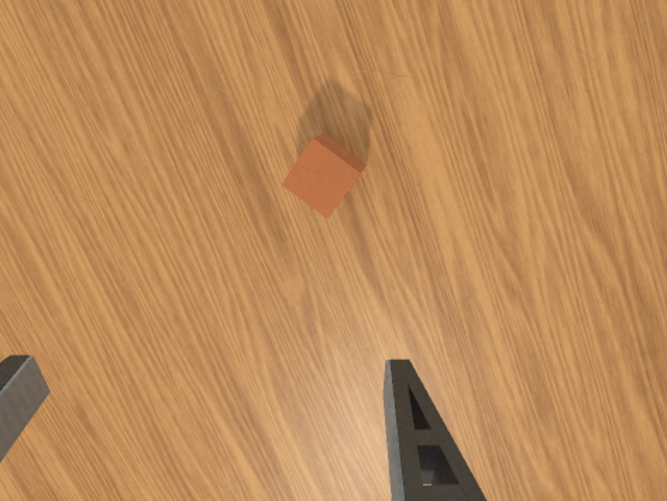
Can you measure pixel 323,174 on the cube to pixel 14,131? Roughly 189mm
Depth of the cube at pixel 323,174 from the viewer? Roughly 198mm
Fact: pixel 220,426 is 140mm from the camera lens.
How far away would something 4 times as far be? 560mm
